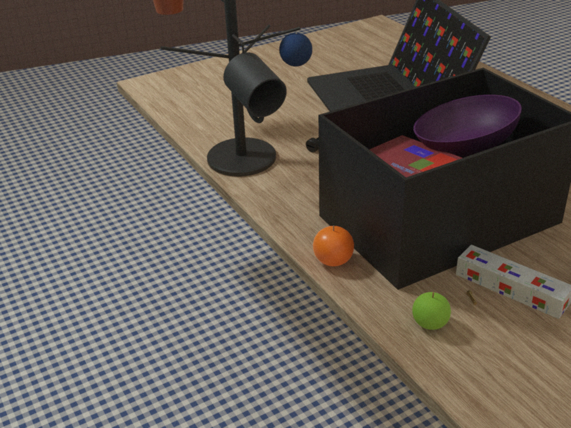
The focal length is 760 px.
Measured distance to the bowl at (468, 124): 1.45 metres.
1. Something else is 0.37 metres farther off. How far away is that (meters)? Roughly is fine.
1.82 metres.
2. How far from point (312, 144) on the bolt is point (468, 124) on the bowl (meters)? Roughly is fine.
0.37 metres.
